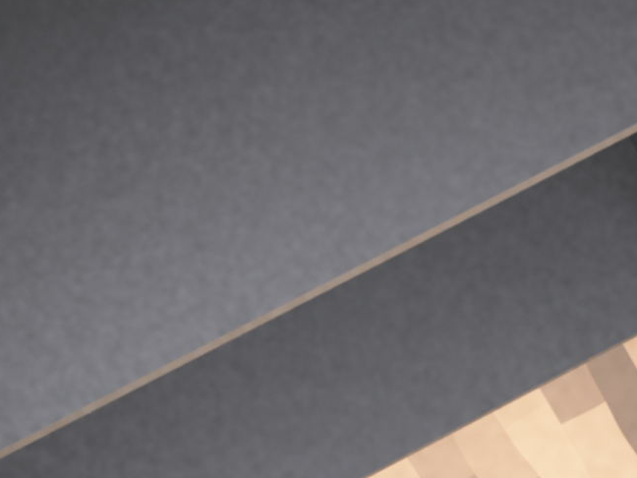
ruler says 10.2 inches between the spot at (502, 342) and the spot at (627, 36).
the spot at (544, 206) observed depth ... 26.8 inches
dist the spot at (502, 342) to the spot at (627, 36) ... 10.2 inches
